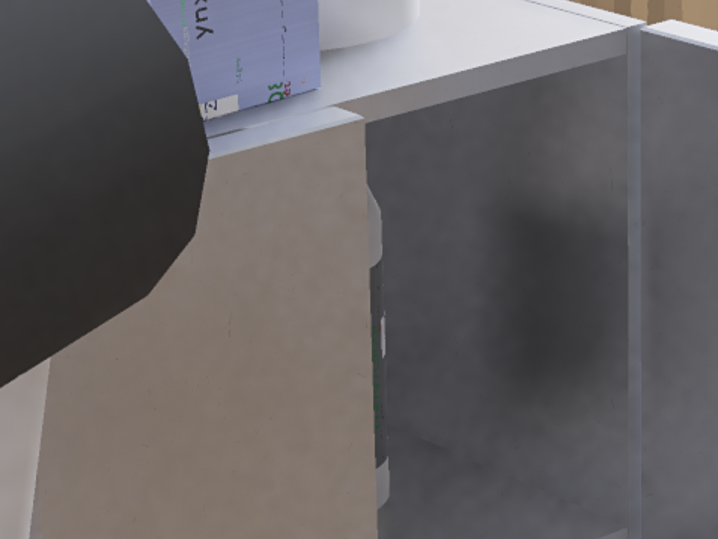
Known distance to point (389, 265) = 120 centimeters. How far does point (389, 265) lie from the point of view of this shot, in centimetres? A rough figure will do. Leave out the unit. 120
